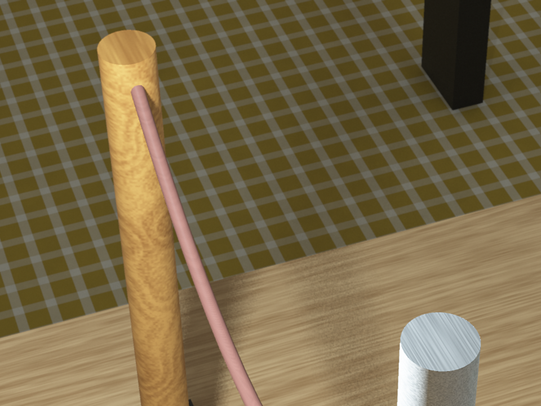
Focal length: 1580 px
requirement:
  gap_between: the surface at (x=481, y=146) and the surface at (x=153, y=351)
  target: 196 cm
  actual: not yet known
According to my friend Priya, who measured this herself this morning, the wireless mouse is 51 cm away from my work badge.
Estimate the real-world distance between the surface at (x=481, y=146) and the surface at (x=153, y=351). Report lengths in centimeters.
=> Straight line: 147 cm.
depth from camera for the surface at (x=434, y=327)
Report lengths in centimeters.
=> I'd say 35 cm.
